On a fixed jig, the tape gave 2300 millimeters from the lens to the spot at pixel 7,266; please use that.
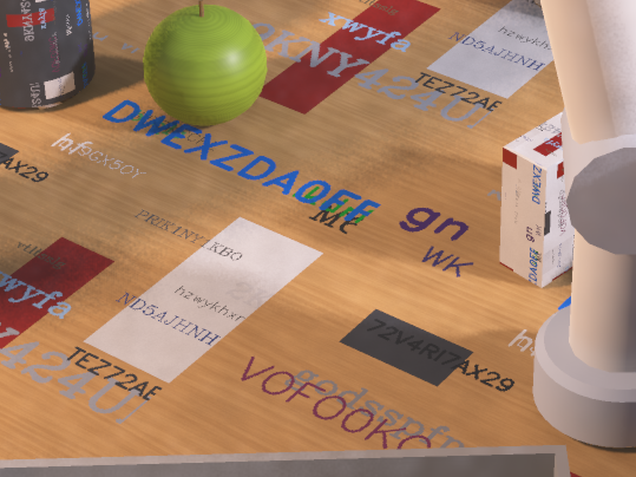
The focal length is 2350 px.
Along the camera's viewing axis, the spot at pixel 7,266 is 2300 millimeters out.
